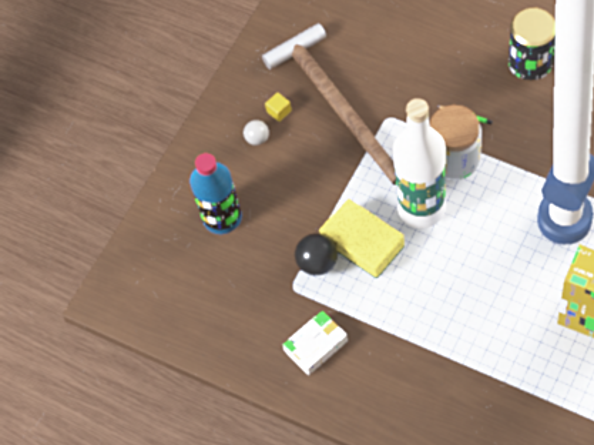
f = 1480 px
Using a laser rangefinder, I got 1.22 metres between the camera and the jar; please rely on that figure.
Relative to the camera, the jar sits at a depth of 1.22 metres.
